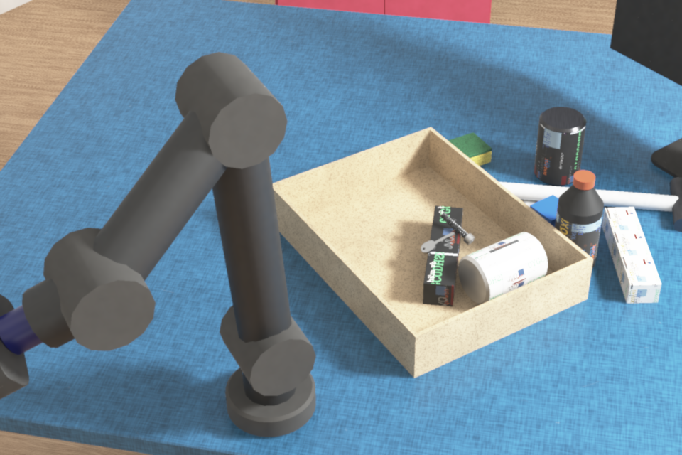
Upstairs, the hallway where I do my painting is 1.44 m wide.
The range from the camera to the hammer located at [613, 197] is 1.86 m.
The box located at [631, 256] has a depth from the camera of 1.72 m.
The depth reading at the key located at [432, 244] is 1.73 m.
